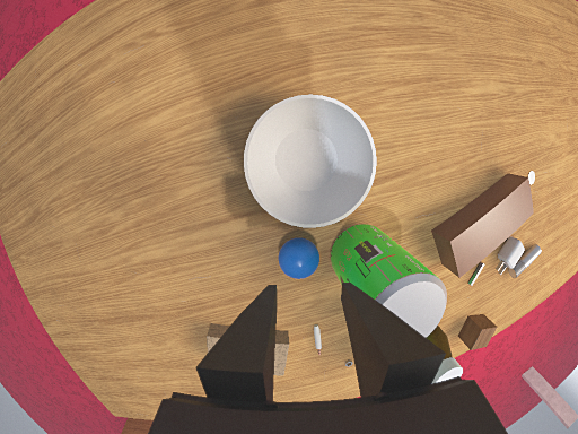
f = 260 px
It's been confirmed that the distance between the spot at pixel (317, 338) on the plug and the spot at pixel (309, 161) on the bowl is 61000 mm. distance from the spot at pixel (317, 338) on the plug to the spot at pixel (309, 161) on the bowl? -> I think there's been a mix-up: it looks like 207 mm, not 61000 mm.
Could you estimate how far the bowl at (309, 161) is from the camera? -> 240 mm
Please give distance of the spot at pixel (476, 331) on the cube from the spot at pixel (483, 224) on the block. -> 179 mm
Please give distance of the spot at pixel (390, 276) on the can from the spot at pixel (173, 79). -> 257 mm
